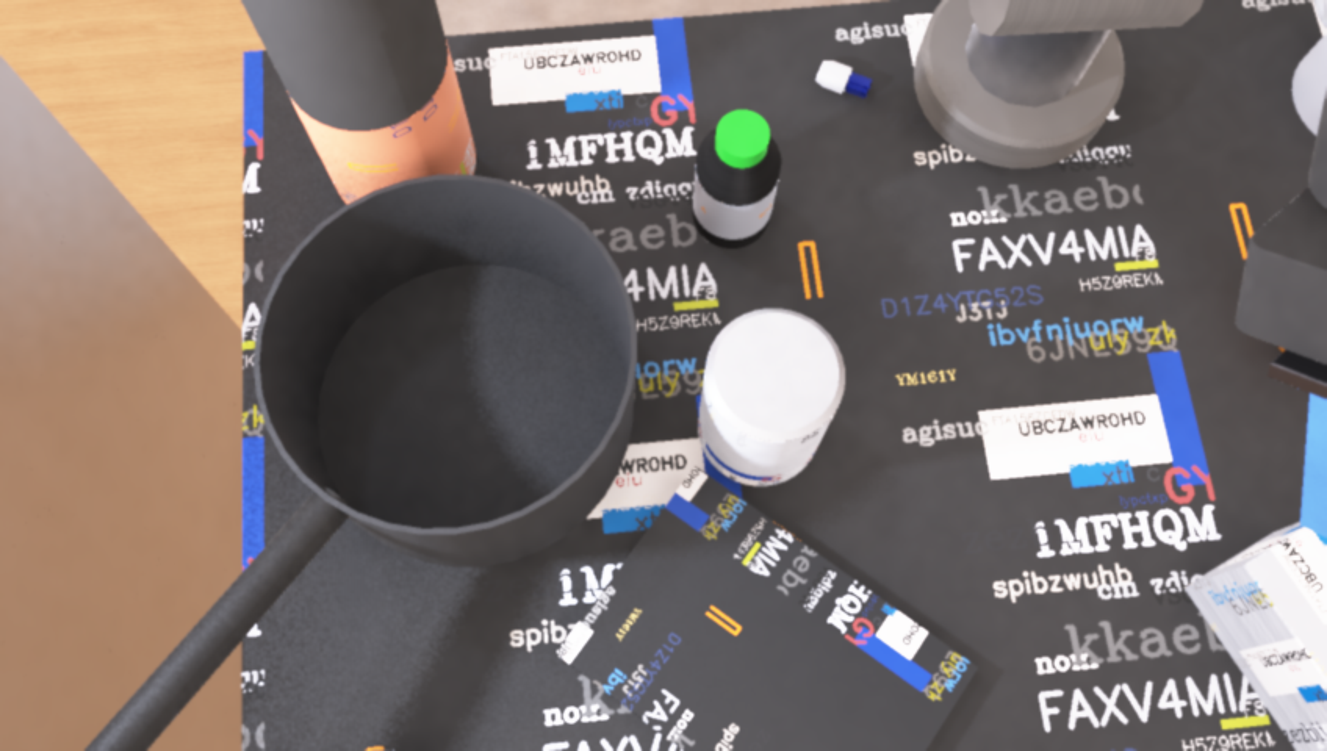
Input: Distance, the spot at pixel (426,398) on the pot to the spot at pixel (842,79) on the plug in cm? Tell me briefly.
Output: Roughly 34.2 cm.
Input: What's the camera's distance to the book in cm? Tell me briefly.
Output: Around 71.4 cm.
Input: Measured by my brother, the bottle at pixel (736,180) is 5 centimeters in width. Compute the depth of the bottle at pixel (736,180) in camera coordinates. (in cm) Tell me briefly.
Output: The camera is 74.7 cm from the bottle at pixel (736,180).
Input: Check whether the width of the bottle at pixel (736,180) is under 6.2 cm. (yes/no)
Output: Yes.
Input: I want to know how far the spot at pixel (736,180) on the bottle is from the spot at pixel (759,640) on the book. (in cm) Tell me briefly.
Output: It comes to 27.2 cm.
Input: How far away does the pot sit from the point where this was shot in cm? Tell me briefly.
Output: Depth: 78.6 cm.
